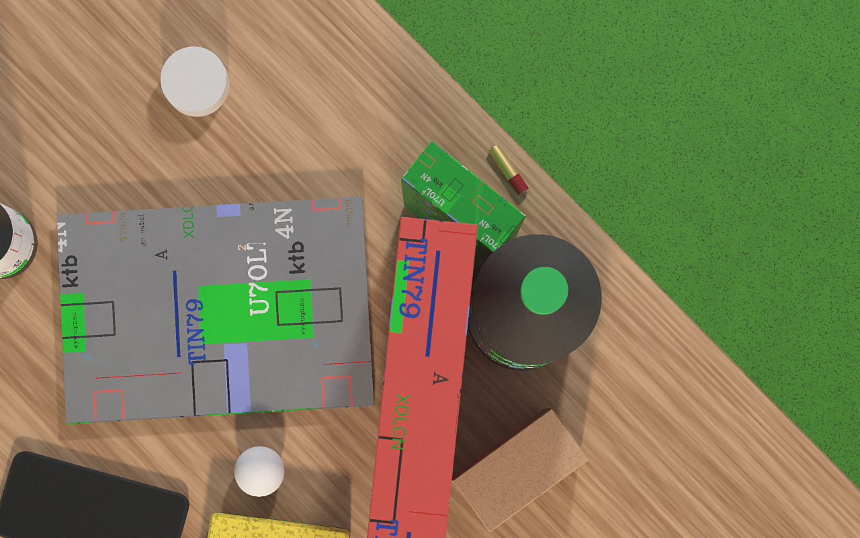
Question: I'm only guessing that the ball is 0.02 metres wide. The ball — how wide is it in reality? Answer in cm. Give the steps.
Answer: Depth: about 146.4 cm
Opposite edges: (234, 471), (284, 471)
Size in pixels = 284 - 234 = 50 px
Focal length: about 1860 px
Actual size = depth * size in pixels / focal length = 146.4 * 50 / 1860 = 3.9 cm
